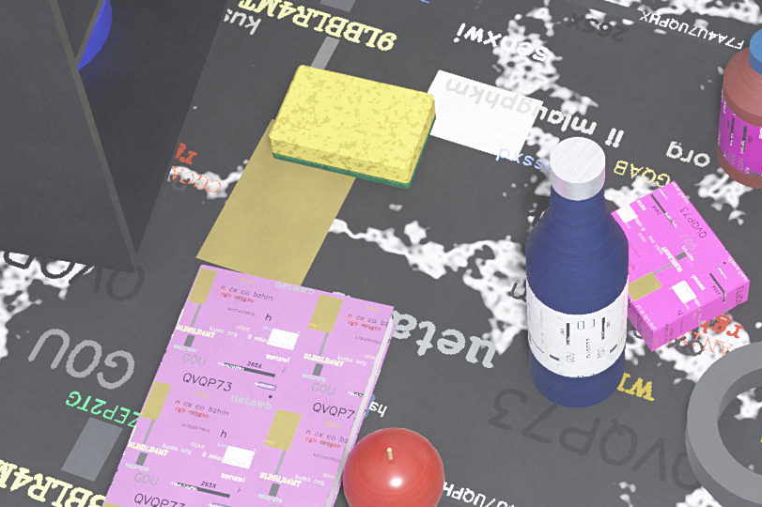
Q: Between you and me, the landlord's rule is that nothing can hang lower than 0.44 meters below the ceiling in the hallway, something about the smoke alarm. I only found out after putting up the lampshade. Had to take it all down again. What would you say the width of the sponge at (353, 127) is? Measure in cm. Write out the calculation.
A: Distance ≈ 146.6 cm
Edges: (341, 173), (363, 79)
Size in pixels = √((363 - 341)² + (173 - 79)²) = 97 px
Focal length ≈ 2220 px
Real size = distance × size in pixels / focal length = 146.6 × 97 / 2220 = 6.4 cm
